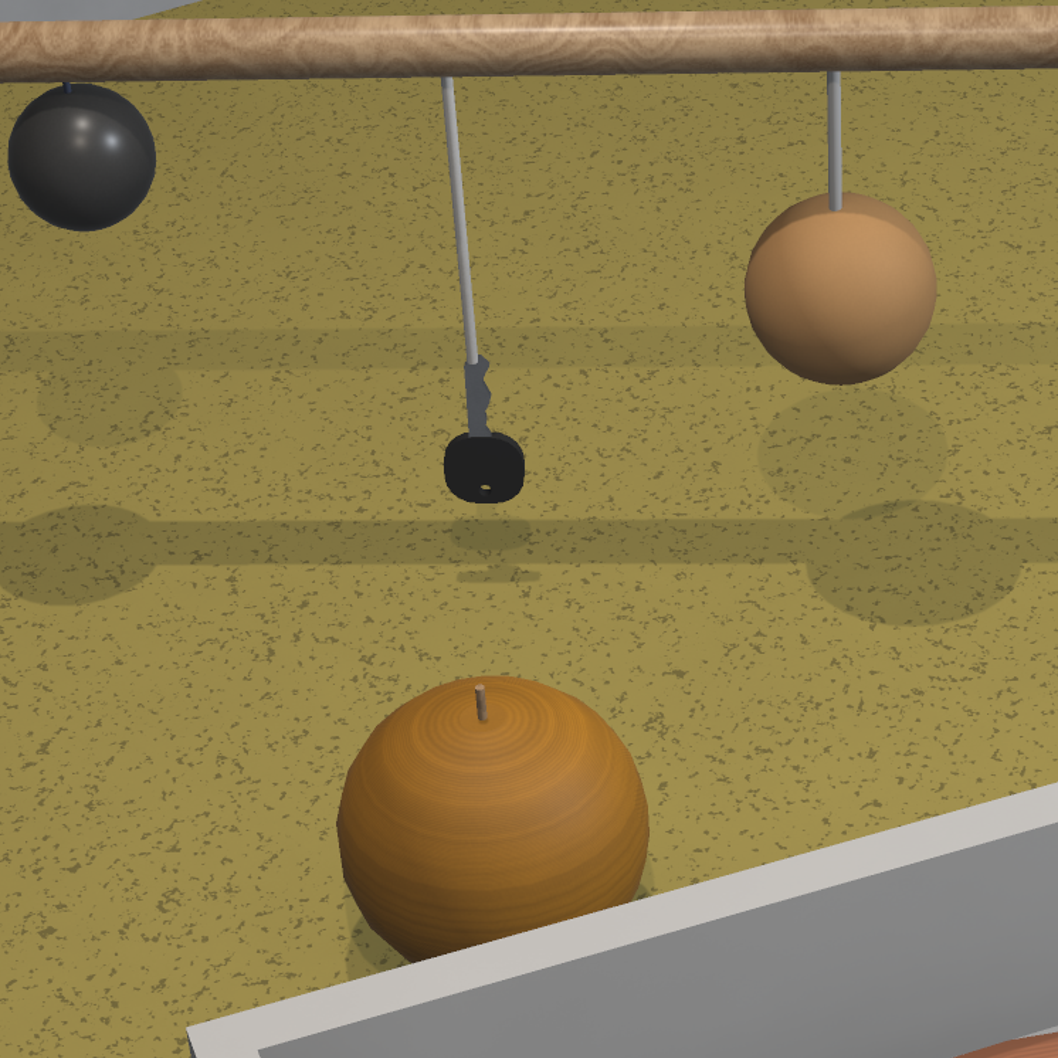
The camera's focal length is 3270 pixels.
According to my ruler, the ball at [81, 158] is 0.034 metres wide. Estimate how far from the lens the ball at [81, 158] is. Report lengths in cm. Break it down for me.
Real size = 3.4 cm (from the question)
Edges: (7, 157), (155, 157)
Apparent size = 155 - 7 = 148 px
Distance = focal length * real size / apparent size = 3270 * 3.4 / 148 = 75.1 cm
